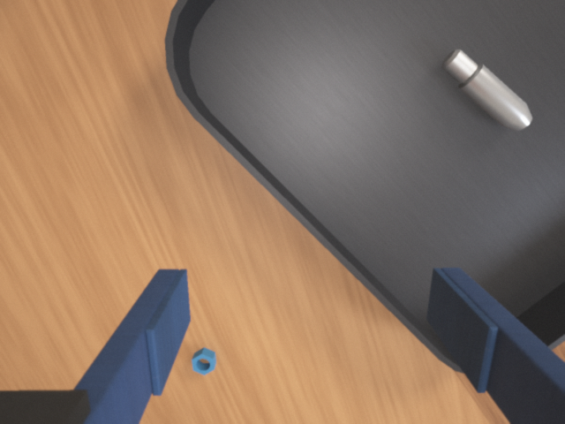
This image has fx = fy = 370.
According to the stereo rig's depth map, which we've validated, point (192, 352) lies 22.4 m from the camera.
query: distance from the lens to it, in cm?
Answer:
22.4 m can't be right. It looks like about 22.4 centimeters.
